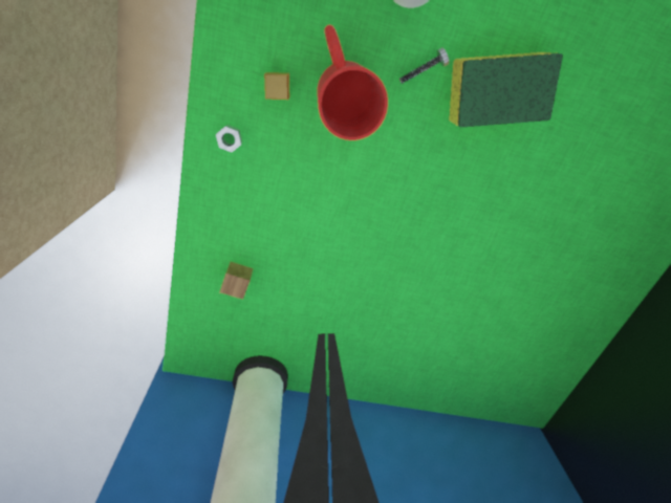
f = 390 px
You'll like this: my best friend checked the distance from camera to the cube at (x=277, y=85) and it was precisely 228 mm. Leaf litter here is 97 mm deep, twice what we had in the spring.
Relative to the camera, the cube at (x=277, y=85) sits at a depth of 228 mm.
